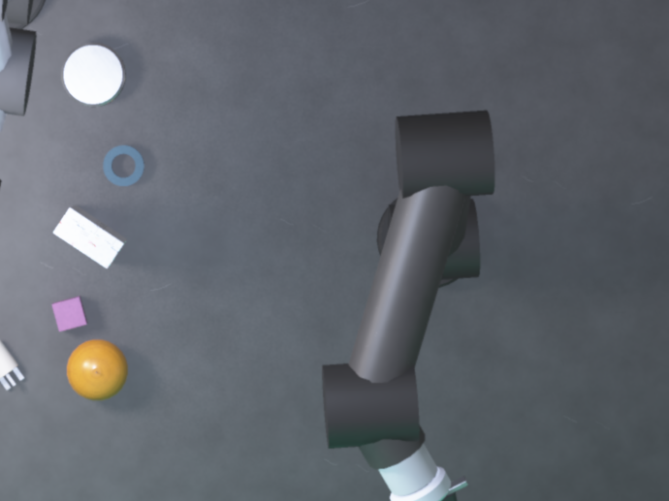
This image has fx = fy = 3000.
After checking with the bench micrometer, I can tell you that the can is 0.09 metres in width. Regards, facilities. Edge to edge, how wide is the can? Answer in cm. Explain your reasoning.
True size ≈ 9.0 cm, as given
No estimate is needed, so the answer is 9.0 cm.
